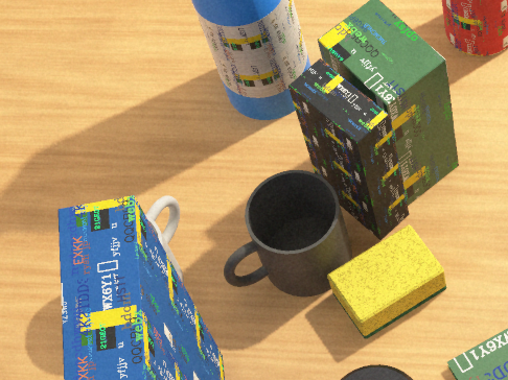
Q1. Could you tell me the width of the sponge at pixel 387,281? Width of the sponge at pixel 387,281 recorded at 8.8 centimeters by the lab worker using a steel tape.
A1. 8.8 centimeters

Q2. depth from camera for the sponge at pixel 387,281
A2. 117 centimeters.

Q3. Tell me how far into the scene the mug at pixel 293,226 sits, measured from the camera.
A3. The depth is 124.6 centimeters.

